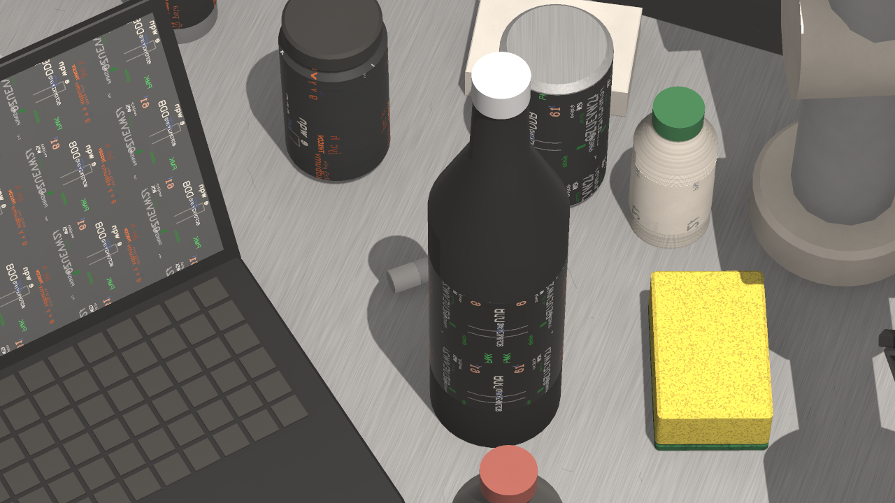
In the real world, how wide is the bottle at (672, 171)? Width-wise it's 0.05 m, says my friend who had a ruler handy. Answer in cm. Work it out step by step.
Actual span = 5.0 cm (given)
No estimate is needed, so the answer is 5.0 cm.
